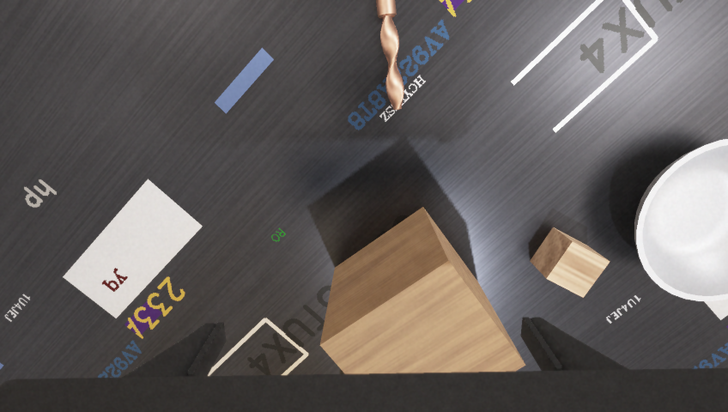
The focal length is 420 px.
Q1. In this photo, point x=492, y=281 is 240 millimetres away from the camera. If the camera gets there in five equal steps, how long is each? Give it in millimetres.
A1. 48 millimetres.

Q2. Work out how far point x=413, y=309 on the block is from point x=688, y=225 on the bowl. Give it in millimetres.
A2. Around 172 millimetres.

